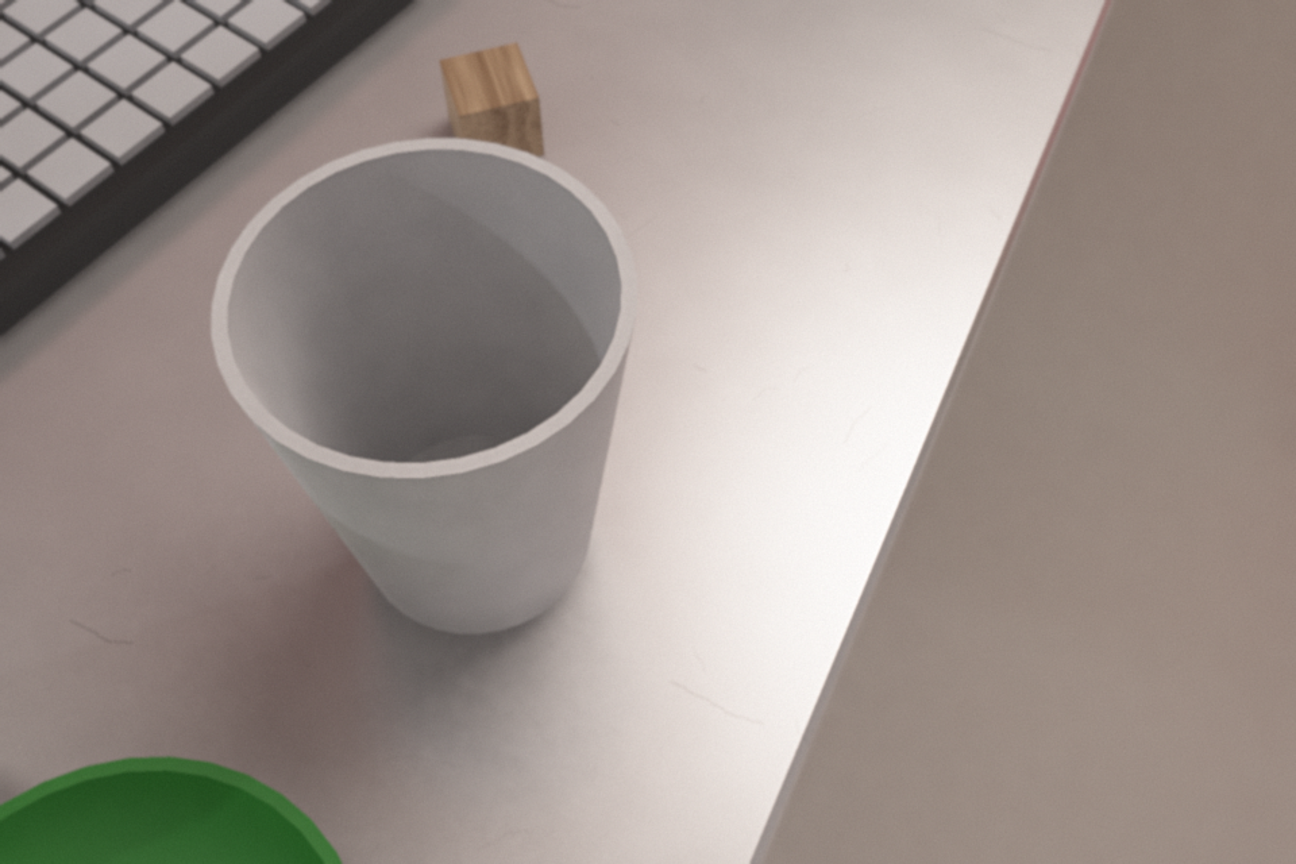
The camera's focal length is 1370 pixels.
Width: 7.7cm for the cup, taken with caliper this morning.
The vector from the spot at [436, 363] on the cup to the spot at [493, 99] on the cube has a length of 9.7cm.
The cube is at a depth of 38.7cm.
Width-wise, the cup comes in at 7.7cm.
